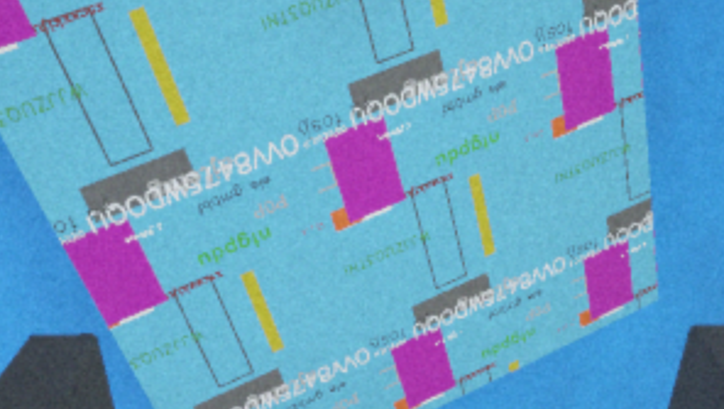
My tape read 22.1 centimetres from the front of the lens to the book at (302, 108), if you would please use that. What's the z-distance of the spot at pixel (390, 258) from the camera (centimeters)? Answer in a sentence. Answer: The camera is 24.8 centimetres from the spot at pixel (390, 258).
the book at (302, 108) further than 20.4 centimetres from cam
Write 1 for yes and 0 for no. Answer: 1
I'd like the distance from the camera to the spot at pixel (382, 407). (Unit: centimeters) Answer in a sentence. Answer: The camera is 26.9 centimetres from the spot at pixel (382, 407).
